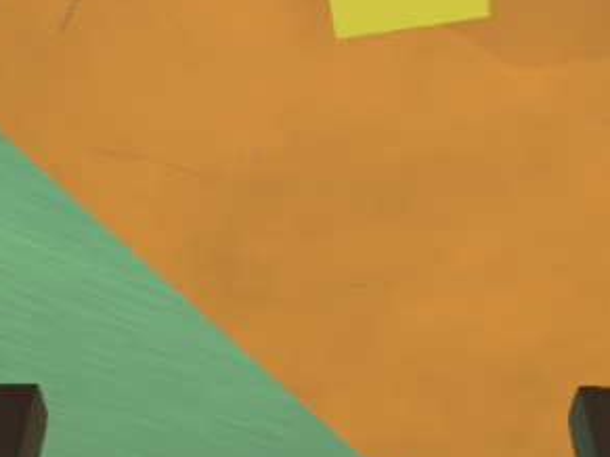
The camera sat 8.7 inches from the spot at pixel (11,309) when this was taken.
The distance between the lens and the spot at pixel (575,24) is 6.5 inches.
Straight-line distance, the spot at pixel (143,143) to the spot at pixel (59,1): 1.3 inches.
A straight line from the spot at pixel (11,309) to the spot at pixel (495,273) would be 4.3 inches long.
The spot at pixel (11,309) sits 8.7 inches from the camera.
